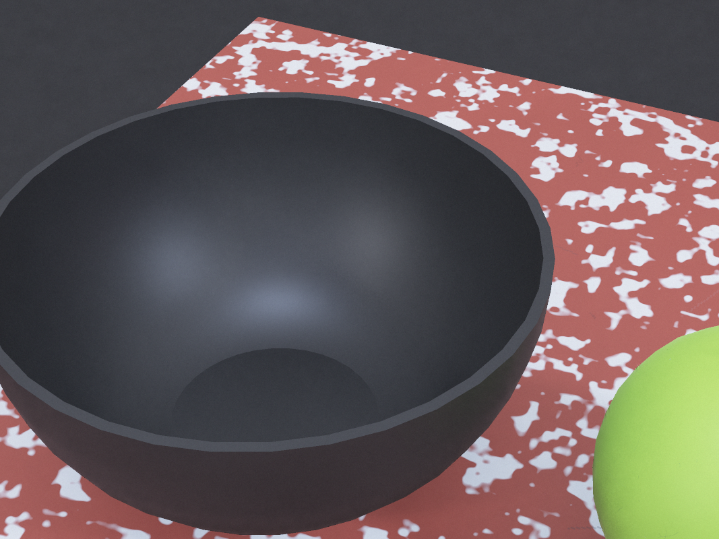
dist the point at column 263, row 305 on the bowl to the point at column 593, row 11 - 221.6 cm
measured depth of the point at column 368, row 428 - 31.8 cm
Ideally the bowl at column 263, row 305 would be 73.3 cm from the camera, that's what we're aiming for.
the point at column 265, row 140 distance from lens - 43.7 cm
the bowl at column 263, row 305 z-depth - 44.2 cm
